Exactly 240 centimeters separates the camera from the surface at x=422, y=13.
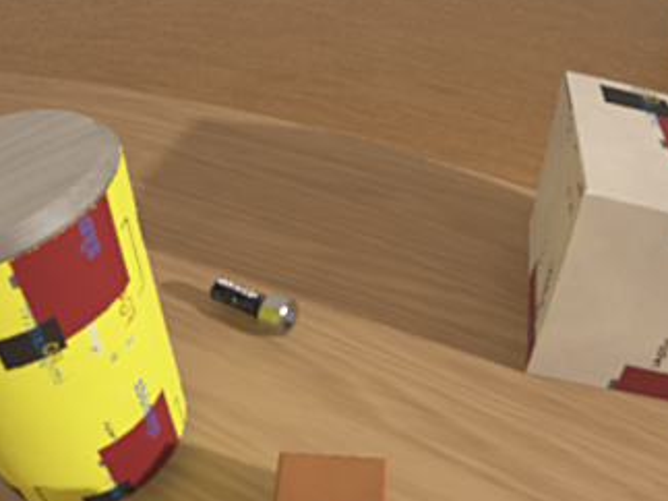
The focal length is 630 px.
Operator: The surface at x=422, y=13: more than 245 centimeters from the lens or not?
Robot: Nope
